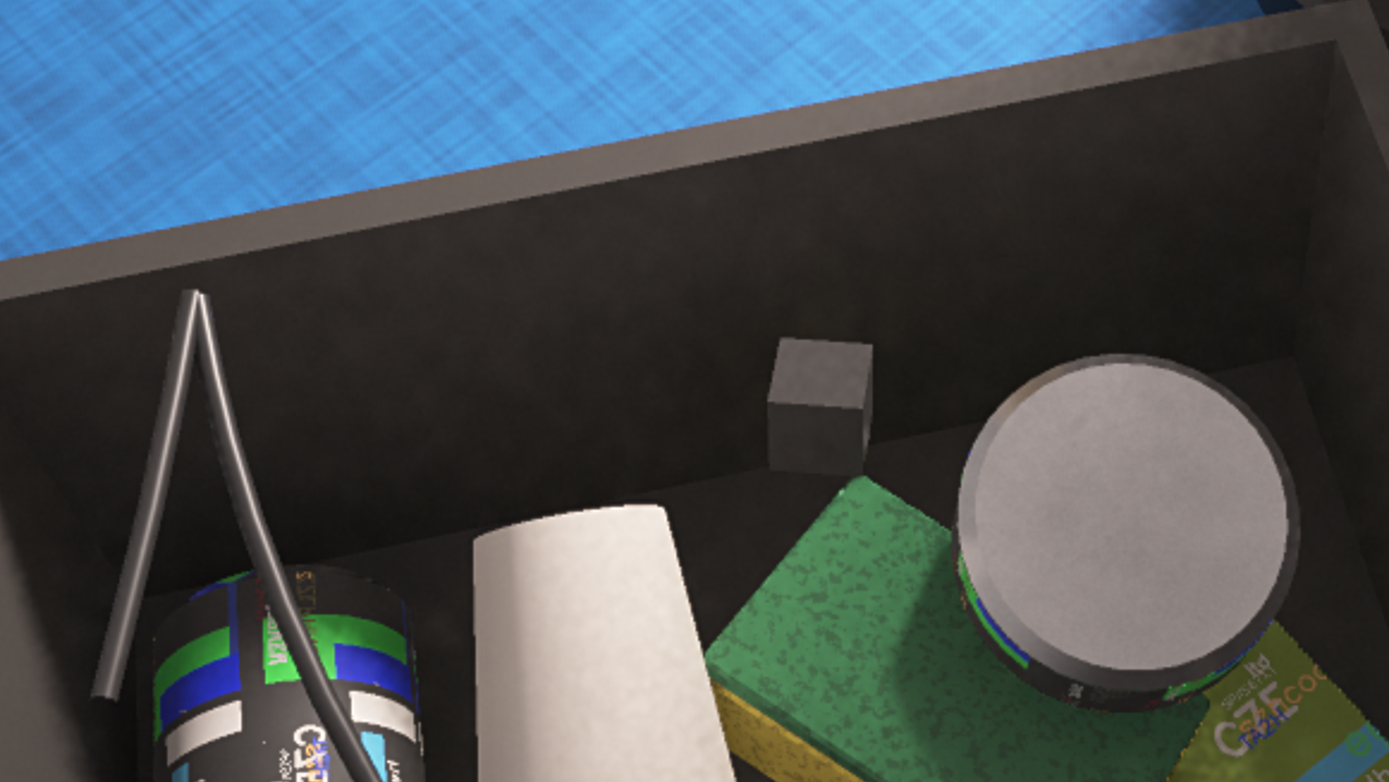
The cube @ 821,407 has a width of 1 inch.
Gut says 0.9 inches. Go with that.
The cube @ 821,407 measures 1 inch across.
